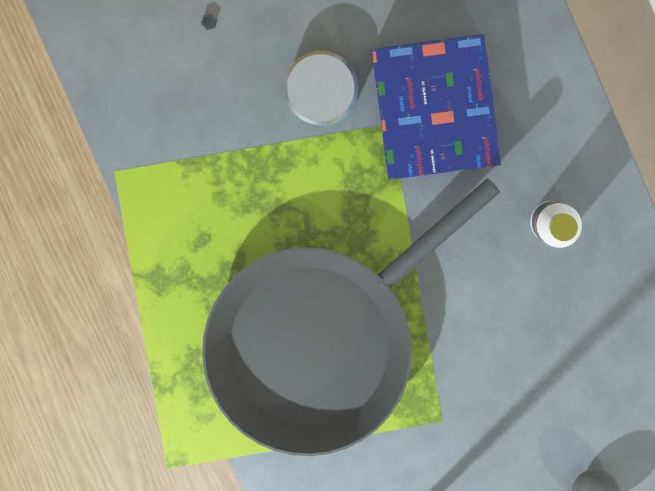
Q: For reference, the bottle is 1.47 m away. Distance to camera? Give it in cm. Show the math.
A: Distance from the camera ≈ 147.0 cm (your figure)
So the depth is 147.0 cm.
